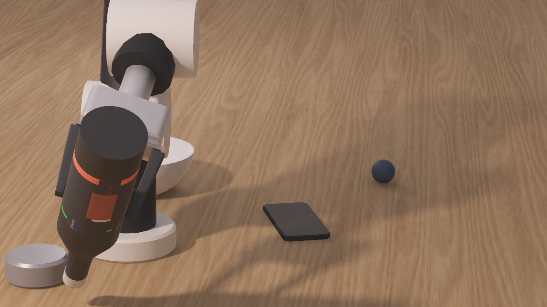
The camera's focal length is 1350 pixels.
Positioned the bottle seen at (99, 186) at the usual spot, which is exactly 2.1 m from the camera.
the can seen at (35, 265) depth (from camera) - 2.47 m
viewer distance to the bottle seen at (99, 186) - 2.1 m
